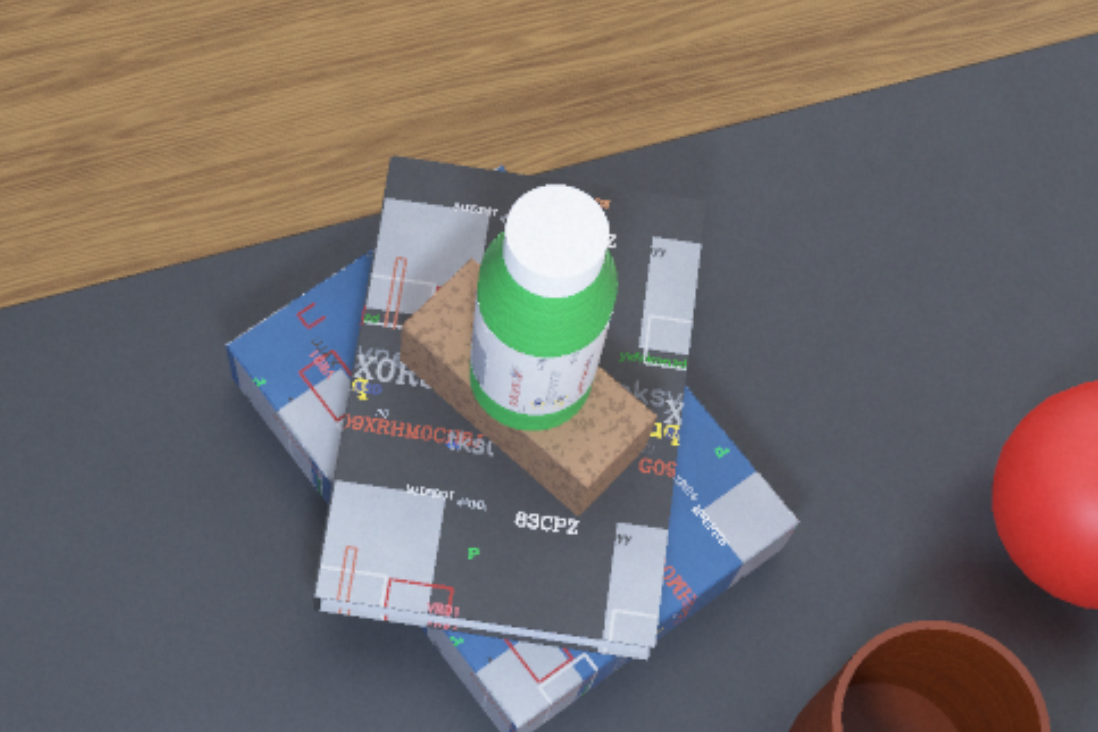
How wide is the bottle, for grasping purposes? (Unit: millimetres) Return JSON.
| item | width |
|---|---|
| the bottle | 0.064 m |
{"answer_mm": 64}
